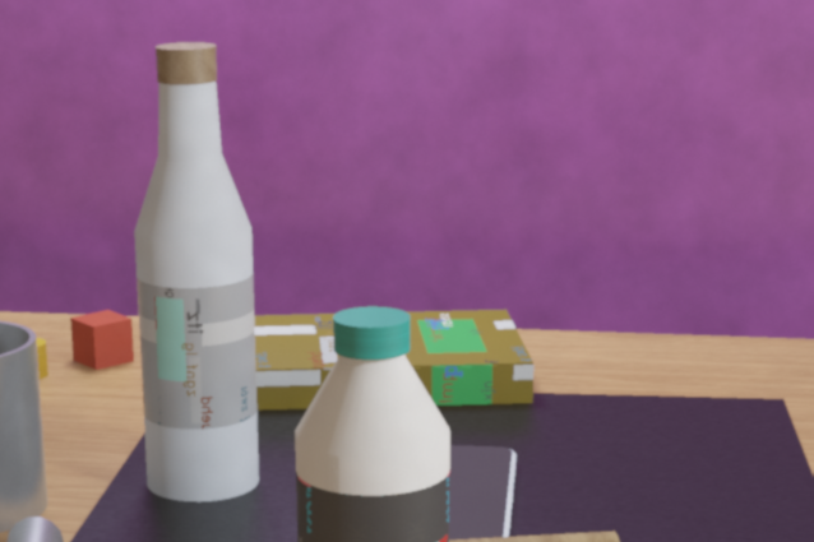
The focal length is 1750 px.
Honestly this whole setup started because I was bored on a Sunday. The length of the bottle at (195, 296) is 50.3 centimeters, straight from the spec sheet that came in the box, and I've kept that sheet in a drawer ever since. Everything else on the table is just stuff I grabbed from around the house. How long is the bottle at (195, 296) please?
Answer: 50.3 centimeters.
